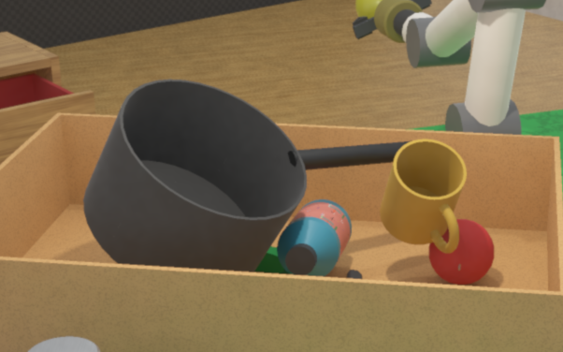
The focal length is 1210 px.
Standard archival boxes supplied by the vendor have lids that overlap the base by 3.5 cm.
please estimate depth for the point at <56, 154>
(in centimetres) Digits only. 147.5
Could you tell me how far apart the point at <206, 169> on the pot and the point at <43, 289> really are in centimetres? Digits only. 29
